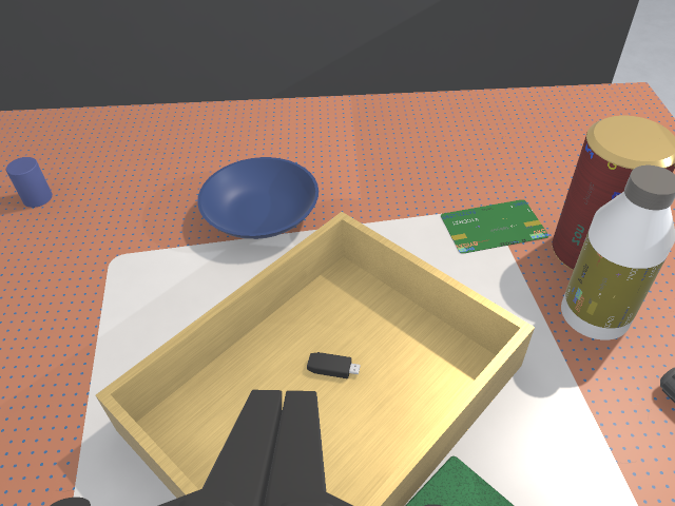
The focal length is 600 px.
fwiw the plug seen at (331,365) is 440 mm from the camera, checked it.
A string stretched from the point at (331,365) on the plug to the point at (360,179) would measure 229 mm.
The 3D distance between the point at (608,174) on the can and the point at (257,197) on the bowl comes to 311 mm.
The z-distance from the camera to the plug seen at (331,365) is 440 mm.
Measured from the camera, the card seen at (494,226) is 552 mm away.
